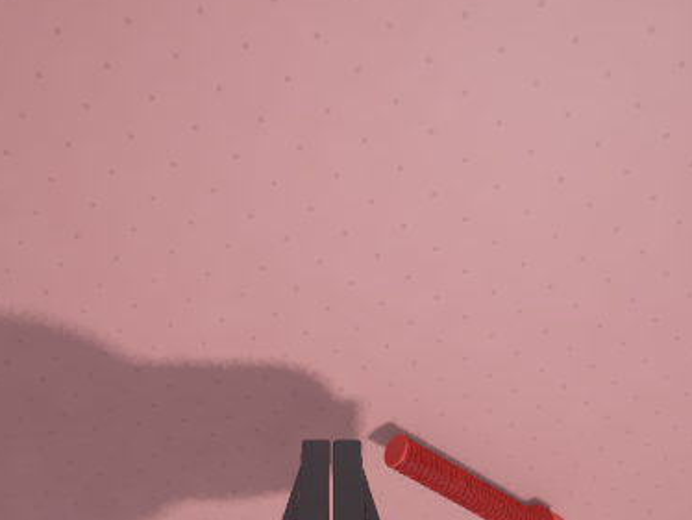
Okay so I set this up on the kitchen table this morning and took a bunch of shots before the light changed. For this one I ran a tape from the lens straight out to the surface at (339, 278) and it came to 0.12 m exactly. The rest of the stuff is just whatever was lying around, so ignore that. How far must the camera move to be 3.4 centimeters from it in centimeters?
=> 8.6
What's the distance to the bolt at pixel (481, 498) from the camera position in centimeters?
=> 14.4
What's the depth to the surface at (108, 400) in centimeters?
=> 14
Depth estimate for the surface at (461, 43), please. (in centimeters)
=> 9.5
